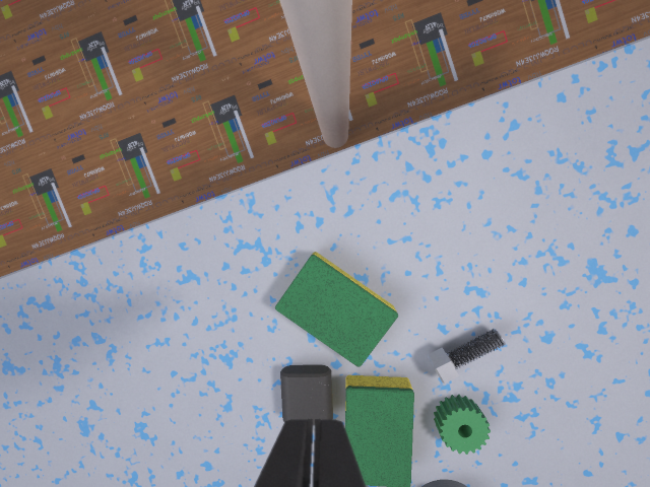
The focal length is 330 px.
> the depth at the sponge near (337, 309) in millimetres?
Roughly 270 millimetres
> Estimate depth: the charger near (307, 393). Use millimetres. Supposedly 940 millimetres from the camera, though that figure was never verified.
Roughly 283 millimetres
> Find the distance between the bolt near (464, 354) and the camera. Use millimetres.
Roughly 275 millimetres
